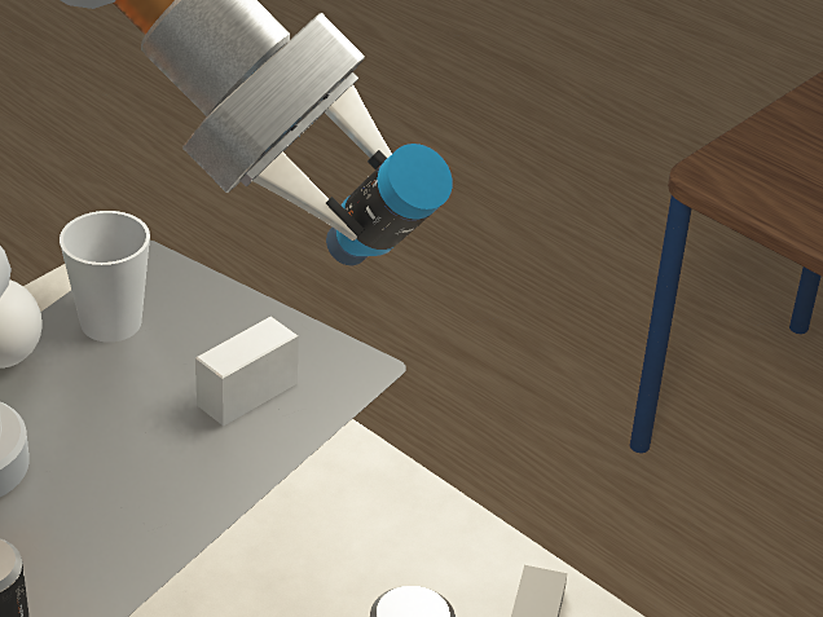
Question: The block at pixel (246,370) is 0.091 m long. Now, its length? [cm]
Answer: 9.1 centimeters.

